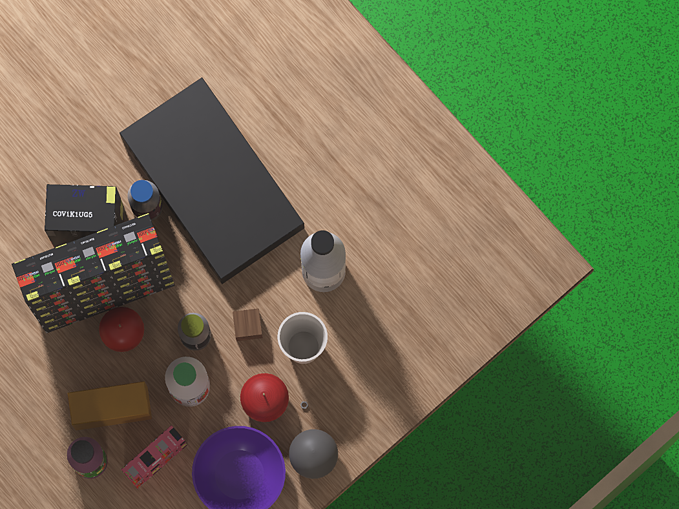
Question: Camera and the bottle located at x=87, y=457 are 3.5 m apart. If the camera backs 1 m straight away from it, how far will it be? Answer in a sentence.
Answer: Going by the figure you gave, it's 4.5 m.

